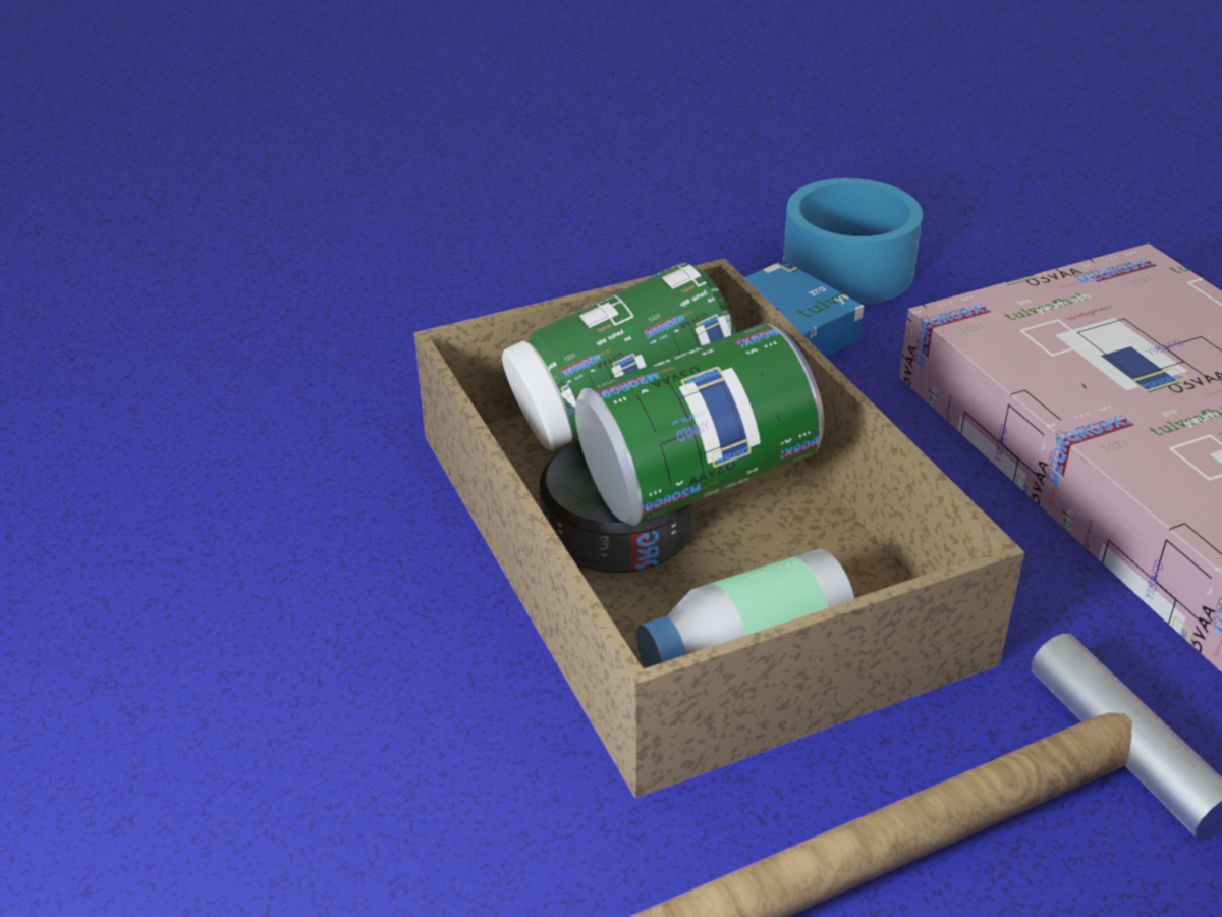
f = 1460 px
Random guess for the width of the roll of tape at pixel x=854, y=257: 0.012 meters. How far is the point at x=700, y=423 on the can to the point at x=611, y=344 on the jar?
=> 0.102 meters
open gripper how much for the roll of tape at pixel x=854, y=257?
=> 0.089 meters
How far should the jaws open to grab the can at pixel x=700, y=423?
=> 0.072 meters
